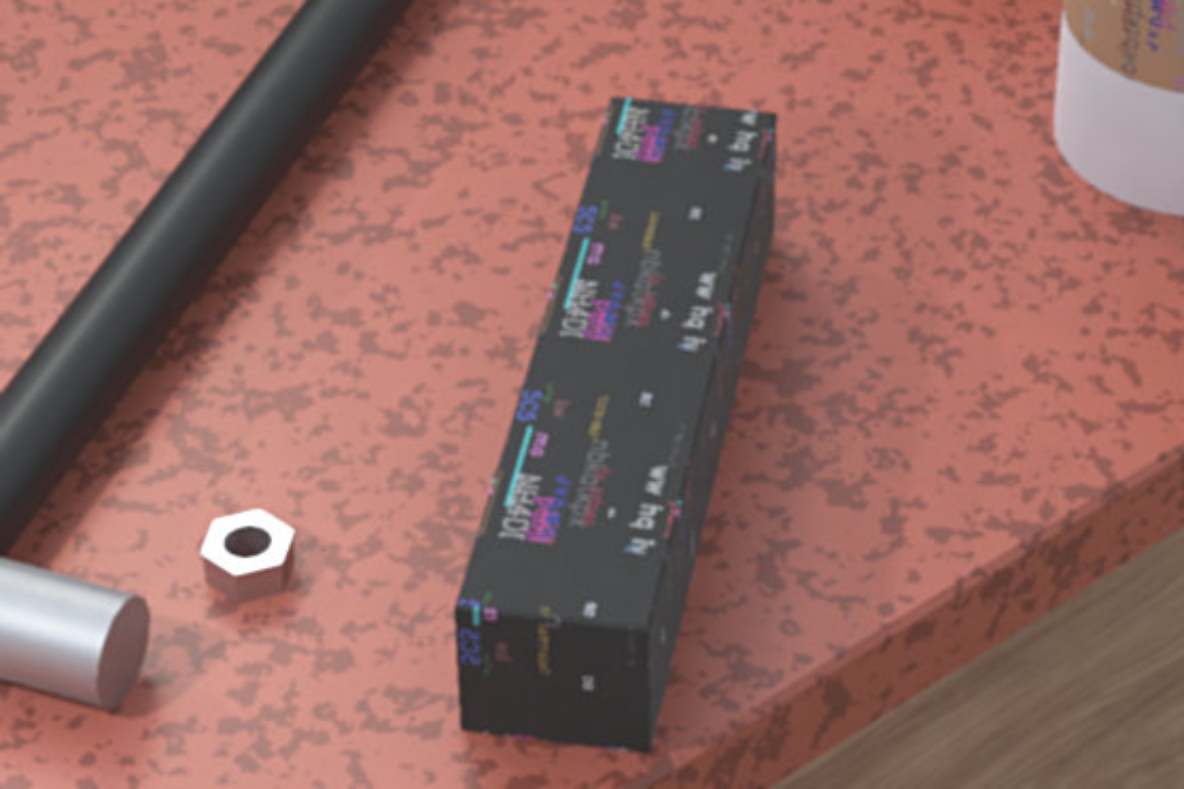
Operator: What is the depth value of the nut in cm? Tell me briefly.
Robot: Estimated at 89 cm.
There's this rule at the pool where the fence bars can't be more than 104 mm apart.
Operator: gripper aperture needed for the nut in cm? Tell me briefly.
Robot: 2.1 cm wide.
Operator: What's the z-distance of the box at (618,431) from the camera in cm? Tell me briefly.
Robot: About 86.7 cm from the camera.
